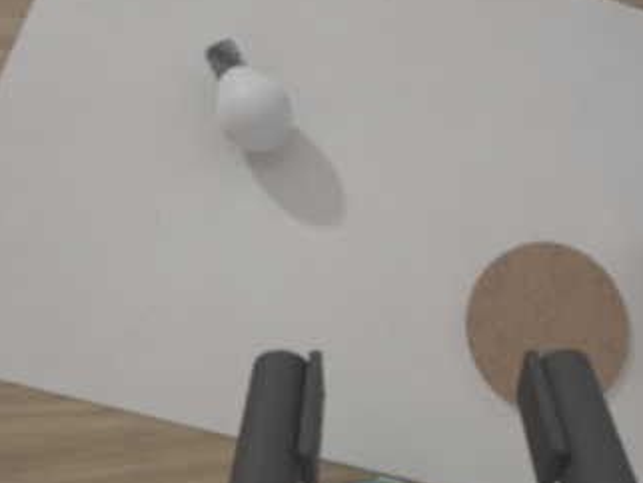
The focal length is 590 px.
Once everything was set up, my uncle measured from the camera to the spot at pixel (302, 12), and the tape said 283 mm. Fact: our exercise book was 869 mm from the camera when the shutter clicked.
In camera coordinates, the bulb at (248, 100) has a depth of 240 mm.
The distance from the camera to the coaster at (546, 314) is 261 mm.
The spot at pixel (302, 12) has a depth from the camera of 283 mm.
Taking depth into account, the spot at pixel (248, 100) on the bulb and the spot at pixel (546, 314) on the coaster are 162 mm apart.
